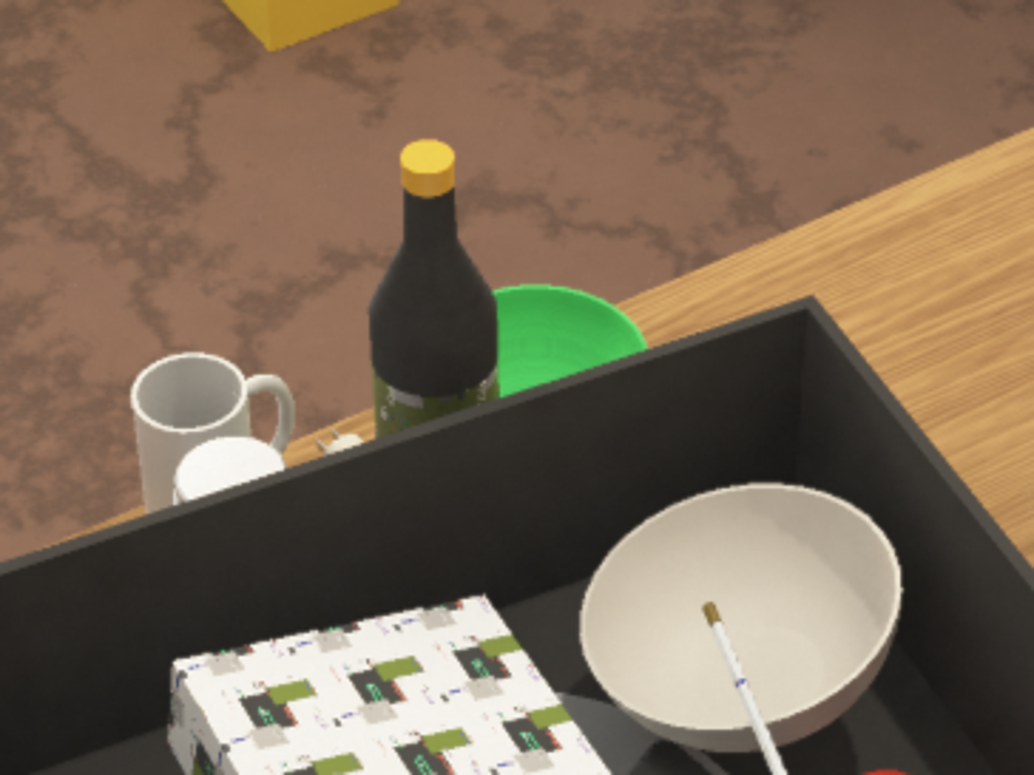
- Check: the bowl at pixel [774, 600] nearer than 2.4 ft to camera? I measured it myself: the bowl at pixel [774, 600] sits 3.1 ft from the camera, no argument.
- no
